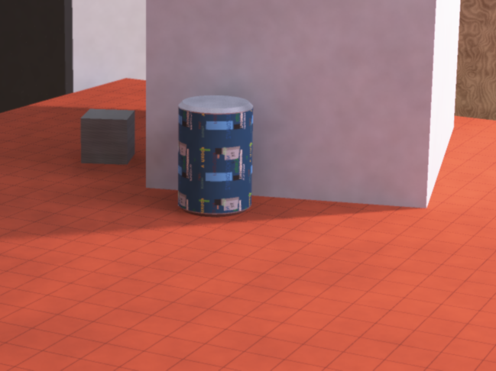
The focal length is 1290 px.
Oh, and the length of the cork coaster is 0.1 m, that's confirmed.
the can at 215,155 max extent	0.12 m
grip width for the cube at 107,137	0.06 m
